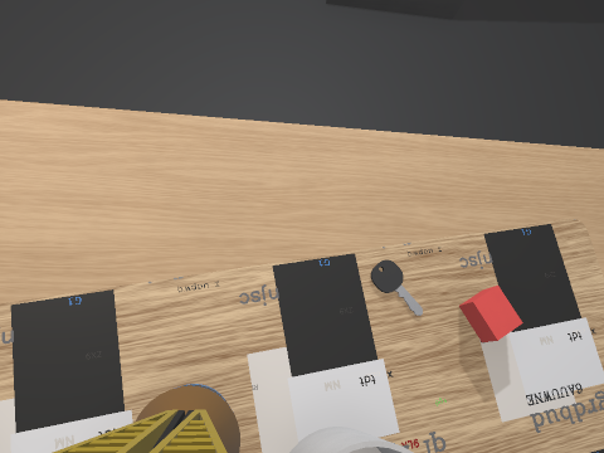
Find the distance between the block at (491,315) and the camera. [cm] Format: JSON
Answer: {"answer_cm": 37.3}
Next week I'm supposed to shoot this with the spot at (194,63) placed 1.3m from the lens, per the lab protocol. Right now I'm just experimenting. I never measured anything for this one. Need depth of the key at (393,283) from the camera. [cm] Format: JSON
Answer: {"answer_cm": 38.8}
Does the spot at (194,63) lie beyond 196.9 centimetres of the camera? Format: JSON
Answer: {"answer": false}
